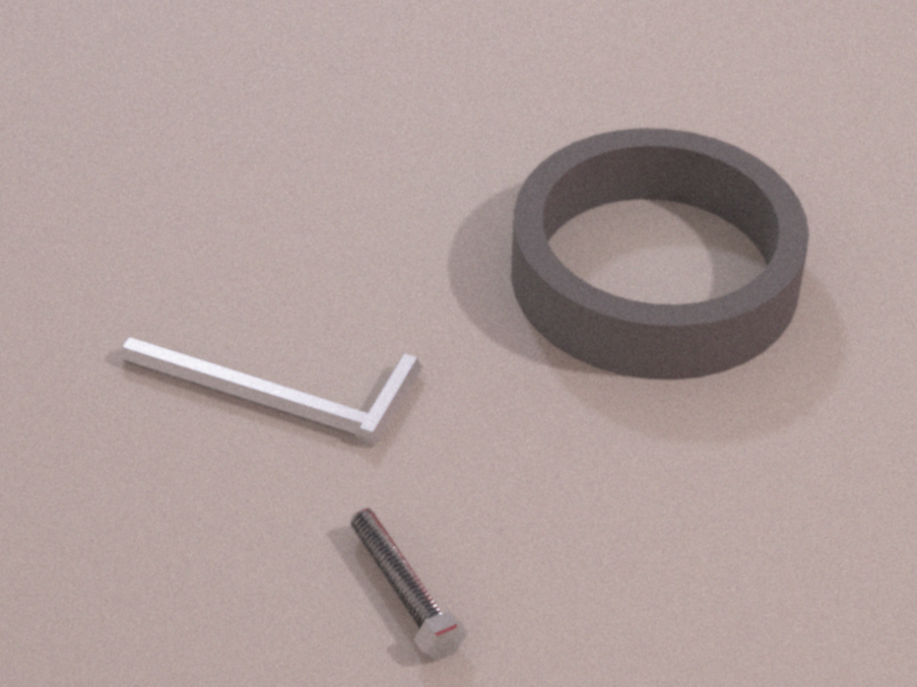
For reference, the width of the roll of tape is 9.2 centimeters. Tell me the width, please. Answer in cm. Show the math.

Physical size ~ 9.2 cm, as given
Answer: 9.2 cm
